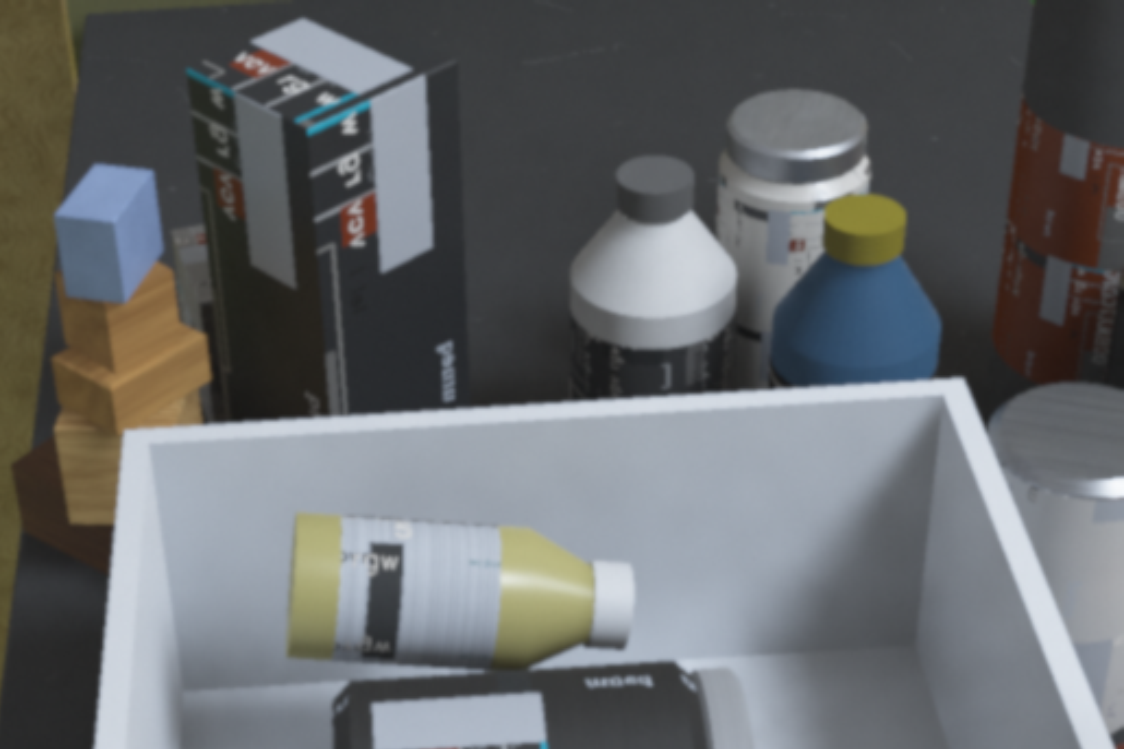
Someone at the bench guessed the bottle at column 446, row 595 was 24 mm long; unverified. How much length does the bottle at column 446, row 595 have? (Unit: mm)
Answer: Approx. 116 mm
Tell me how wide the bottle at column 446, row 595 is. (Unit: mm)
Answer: Approx. 47 mm
